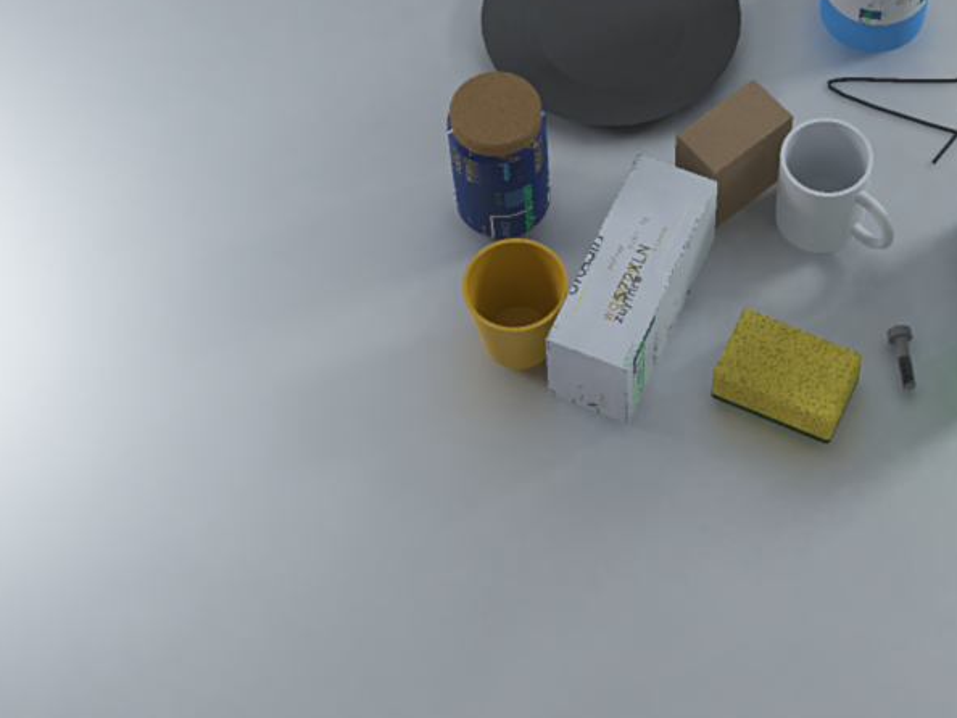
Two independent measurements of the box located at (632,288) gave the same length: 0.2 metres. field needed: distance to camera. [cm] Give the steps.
True span ≈ 20.0 cm (your figure)
Endpoints: (577, 402), (685, 170)
Span in the image = √((685 - 577)² + (402 - 170)²) = 256 px
Focal length ≈ 2490 px
Depth = focal length · true span / span in the image = 2490 · 20.0 / 256 = 194.5 cm
